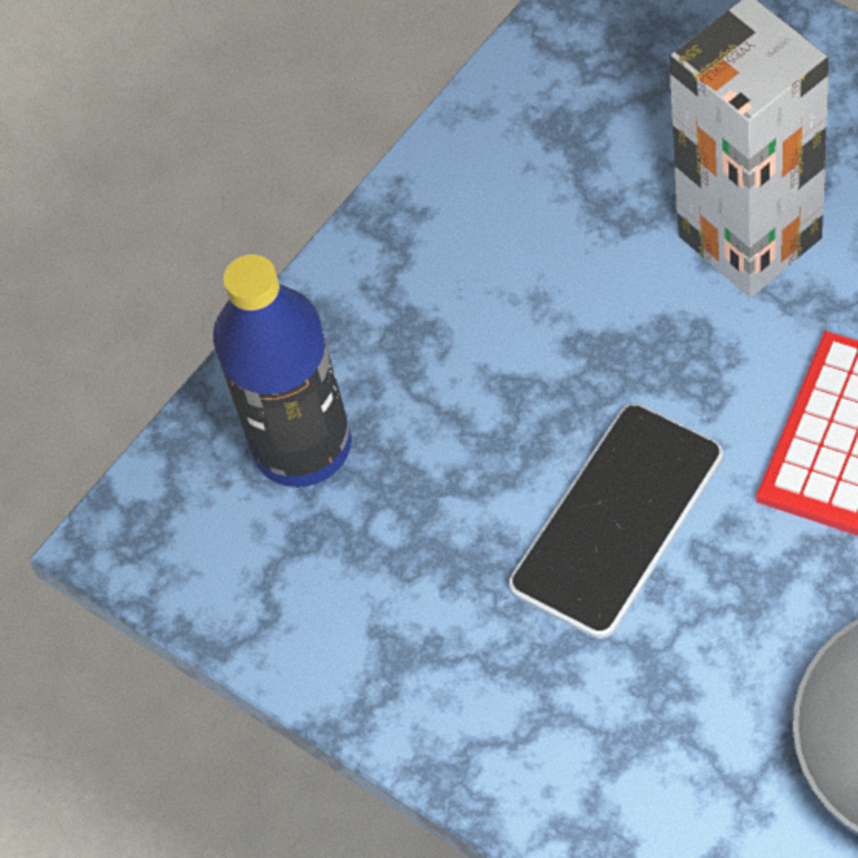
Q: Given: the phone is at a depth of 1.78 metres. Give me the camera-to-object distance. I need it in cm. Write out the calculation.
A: Distance from the camera = 178.0 cm (as stated)
No estimate is needed, so the answer is 178.0 cm.
